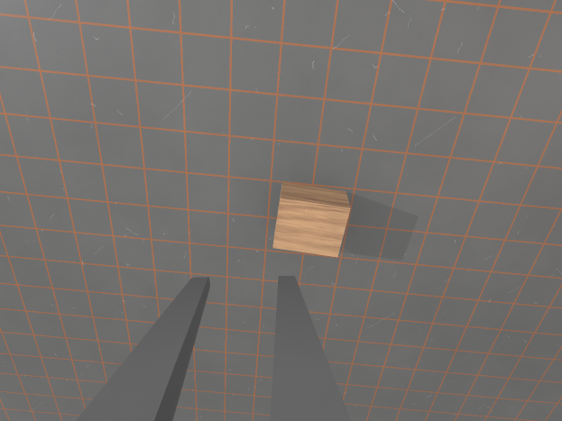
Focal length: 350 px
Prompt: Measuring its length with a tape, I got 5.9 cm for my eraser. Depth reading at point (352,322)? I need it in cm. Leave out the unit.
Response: 28.4

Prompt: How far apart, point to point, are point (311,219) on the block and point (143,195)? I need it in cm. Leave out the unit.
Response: 11.6

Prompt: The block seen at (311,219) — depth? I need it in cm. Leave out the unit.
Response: 21.3

